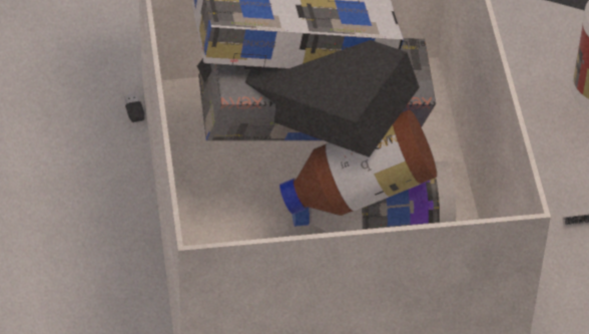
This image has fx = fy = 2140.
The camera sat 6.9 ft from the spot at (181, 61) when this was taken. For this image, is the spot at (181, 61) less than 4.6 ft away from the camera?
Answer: No.
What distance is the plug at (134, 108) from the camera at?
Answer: 6.8 ft.
